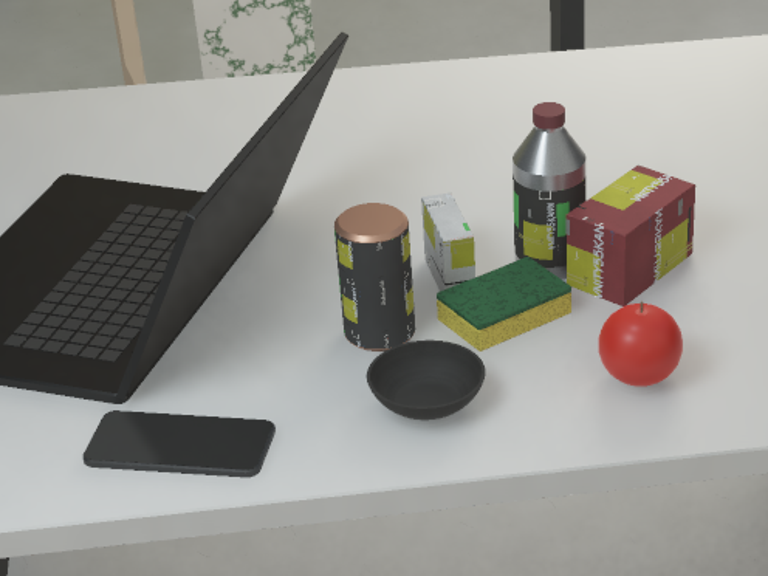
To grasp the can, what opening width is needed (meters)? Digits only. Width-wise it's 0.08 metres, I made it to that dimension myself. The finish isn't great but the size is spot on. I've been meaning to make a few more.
0.08
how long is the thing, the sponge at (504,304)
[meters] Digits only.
0.15
